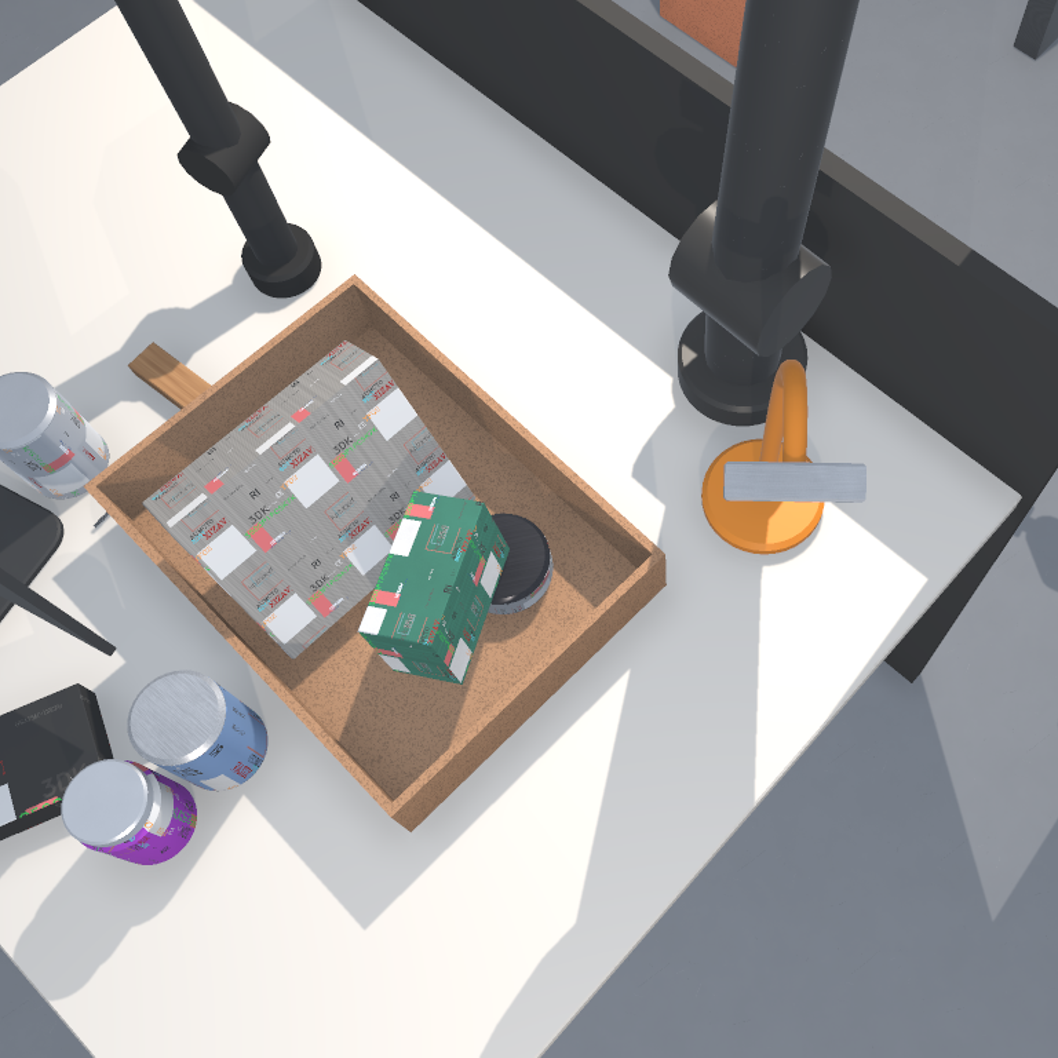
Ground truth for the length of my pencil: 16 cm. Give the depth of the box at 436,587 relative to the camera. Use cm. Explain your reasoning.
Physical size ≈ 14.8 cm
Opposite edges: (405, 672), (465, 499)
Apparent size = √((465 - 405)² + (672 - 499)²) = 183 px
Focal length ≈ 1200 px
Distance = focal length × physical size / apparent size = 1200 × 14.8 / 183 = 97.0 cm
